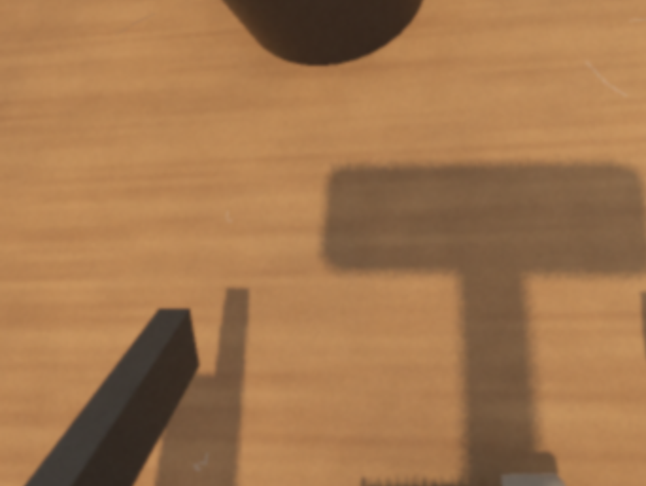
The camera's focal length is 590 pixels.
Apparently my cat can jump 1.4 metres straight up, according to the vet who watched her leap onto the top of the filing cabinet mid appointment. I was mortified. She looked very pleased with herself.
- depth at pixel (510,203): 0.14 metres
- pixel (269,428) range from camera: 0.14 metres
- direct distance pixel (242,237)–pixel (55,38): 0.11 metres
